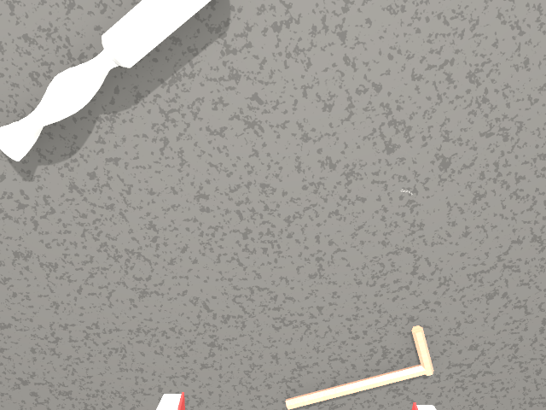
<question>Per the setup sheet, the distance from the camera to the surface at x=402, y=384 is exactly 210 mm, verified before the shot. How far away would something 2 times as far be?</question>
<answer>420 mm</answer>
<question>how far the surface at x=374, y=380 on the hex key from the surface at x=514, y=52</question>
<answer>roughly 133 mm</answer>
